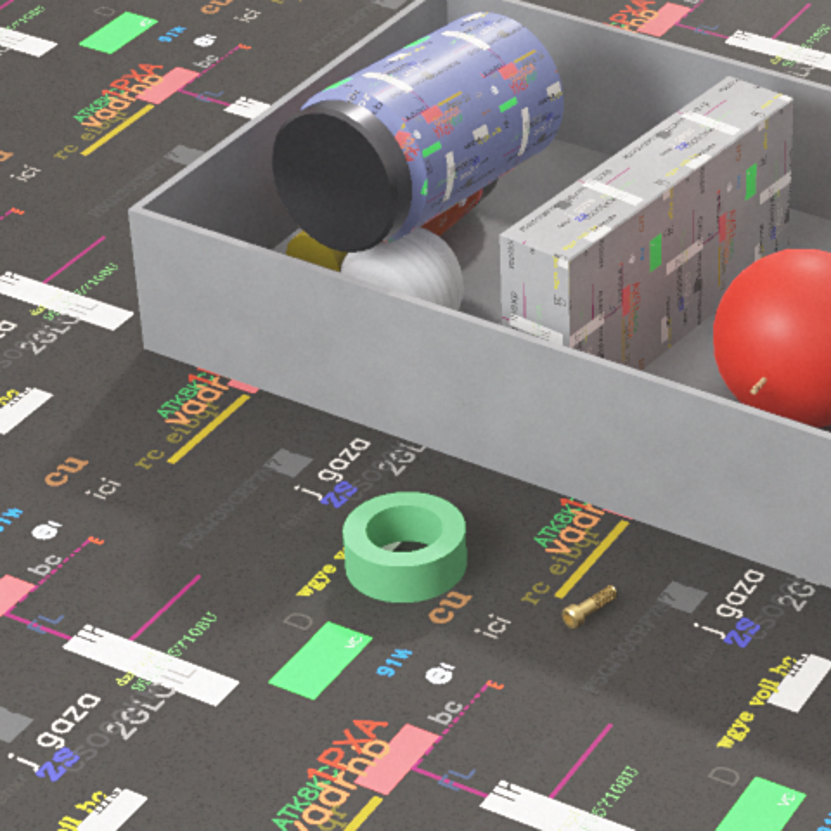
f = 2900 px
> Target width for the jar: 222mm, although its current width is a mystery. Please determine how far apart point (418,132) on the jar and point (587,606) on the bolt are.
233mm
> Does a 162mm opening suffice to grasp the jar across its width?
yes
